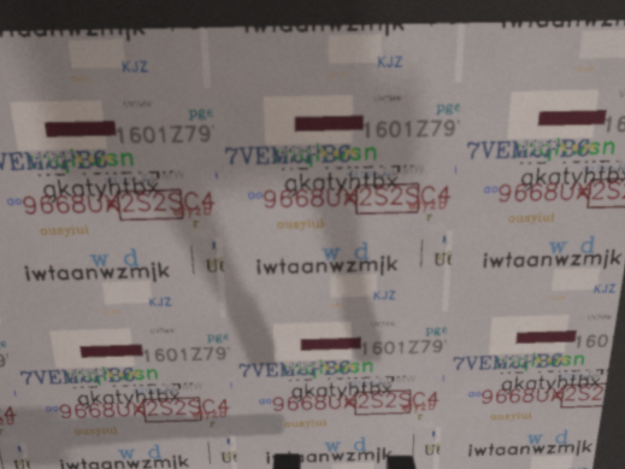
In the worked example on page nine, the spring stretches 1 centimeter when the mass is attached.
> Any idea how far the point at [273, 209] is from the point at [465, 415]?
9.3 centimeters
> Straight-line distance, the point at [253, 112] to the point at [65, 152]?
5.3 centimeters
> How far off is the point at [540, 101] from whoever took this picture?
15.8 centimeters
